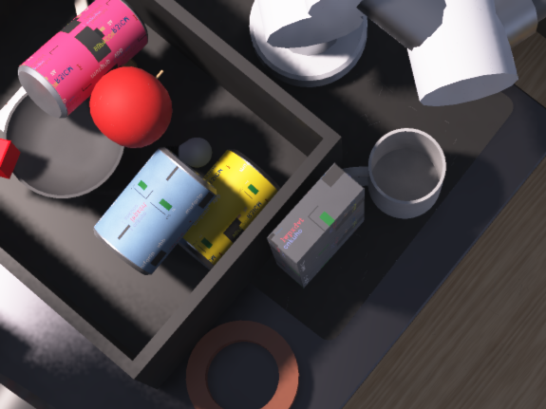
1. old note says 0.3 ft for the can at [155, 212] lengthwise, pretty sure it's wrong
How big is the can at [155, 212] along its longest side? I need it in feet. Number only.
0.4
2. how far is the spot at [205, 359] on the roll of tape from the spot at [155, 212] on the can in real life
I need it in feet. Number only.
0.6
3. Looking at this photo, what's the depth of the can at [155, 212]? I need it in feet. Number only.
4.8
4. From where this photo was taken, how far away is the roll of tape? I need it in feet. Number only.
5.1
